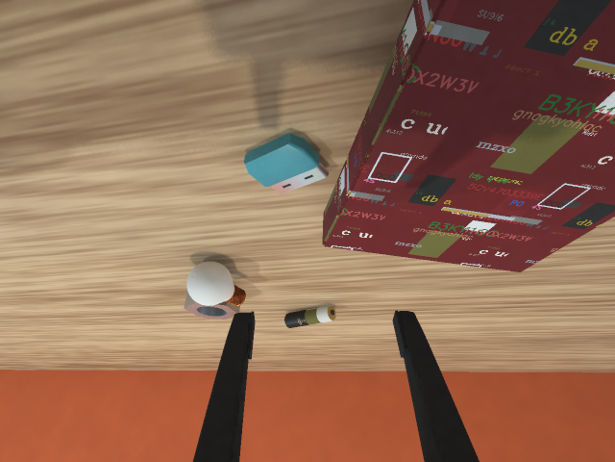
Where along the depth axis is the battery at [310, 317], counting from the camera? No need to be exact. roughly 35 centimeters
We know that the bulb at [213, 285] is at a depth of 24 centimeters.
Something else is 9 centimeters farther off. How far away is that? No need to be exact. 33 centimeters
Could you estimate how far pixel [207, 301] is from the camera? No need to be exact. roughly 24 centimeters
